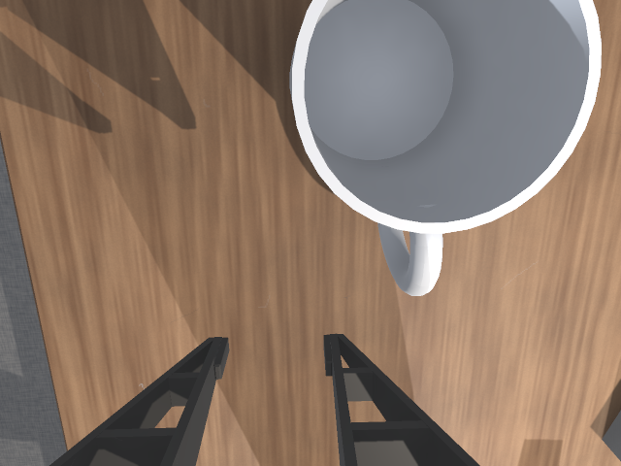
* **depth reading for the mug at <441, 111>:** 8.4in
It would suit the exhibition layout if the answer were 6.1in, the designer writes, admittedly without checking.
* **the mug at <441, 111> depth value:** 8.4in
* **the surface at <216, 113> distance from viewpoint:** 8.4in
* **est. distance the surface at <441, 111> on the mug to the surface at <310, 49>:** 2.6in
